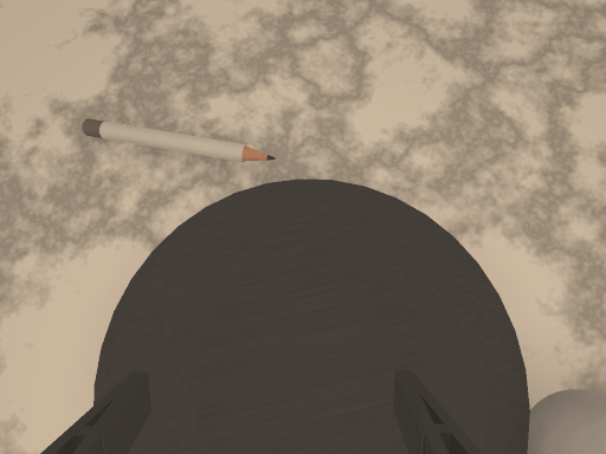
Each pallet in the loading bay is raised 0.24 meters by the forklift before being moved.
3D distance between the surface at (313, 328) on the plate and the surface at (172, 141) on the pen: 0.14 meters.
